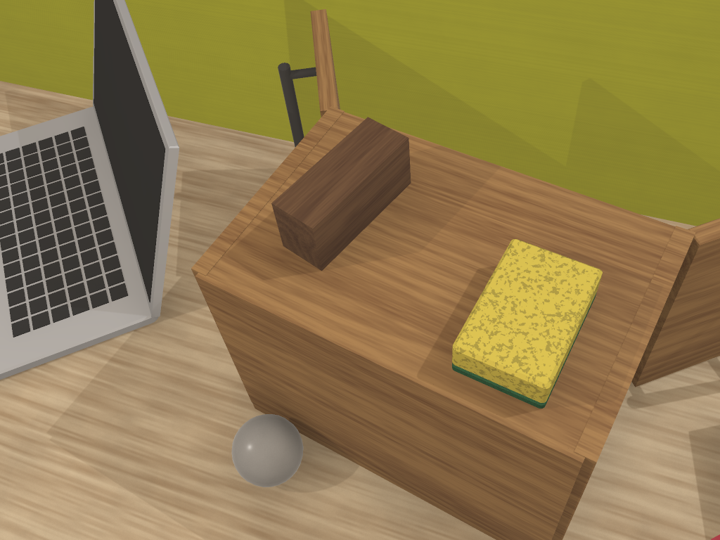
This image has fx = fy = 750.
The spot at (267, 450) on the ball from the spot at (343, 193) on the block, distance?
22.1 cm
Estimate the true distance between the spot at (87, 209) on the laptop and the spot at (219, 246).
35 cm
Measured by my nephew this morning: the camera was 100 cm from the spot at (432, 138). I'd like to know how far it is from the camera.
100 cm
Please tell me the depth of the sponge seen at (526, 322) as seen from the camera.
40.1 cm
